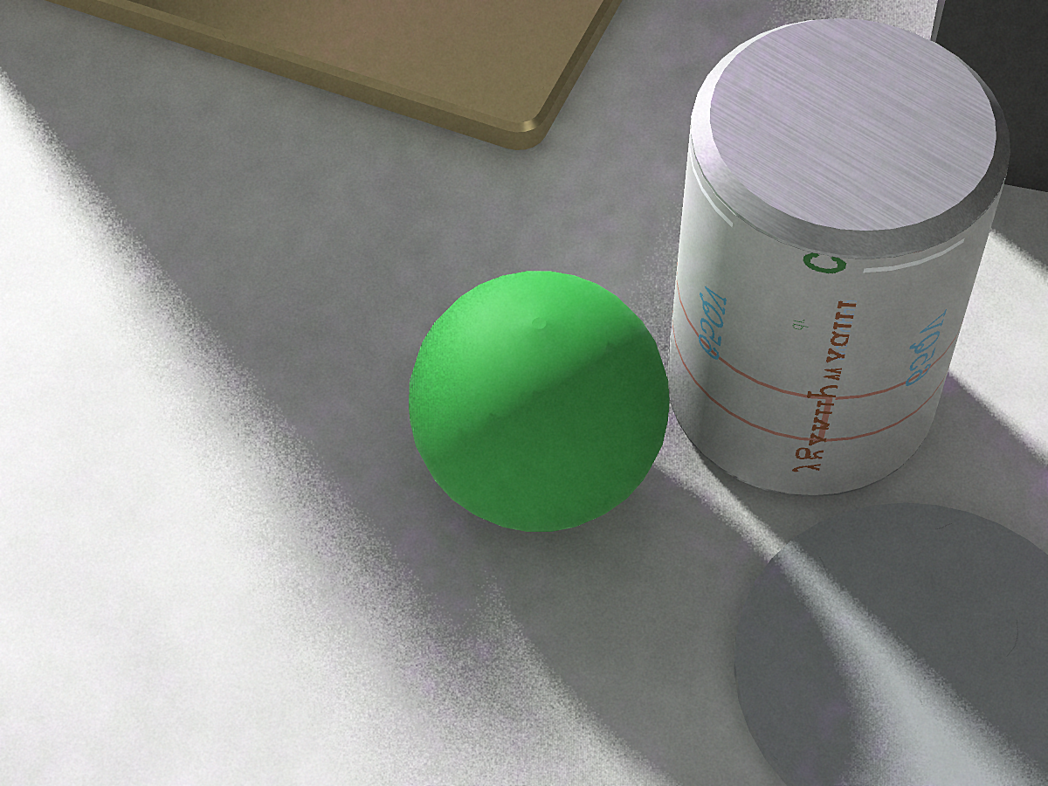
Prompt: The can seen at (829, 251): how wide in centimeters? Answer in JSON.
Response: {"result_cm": 7.2}

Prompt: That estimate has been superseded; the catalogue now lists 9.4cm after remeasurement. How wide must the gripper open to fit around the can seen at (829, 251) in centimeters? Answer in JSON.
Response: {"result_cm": 9.4}

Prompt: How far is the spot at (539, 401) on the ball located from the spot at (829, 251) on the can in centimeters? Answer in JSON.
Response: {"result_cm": 10.4}

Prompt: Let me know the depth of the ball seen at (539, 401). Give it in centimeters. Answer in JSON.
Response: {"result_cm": 61.2}

